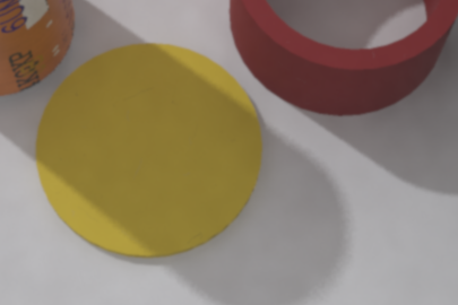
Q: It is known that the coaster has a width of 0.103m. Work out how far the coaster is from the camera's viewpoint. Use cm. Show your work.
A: Real size ~ 10.3 cm (given)
Edges: (35, 150), (261, 150)
Apparent size = 261 - 35 = 226 px
Focal length ~ 1220 px
Depth = focal length * real size / apparent size = 1220 * 10.3 / 226 = 55.6 cm
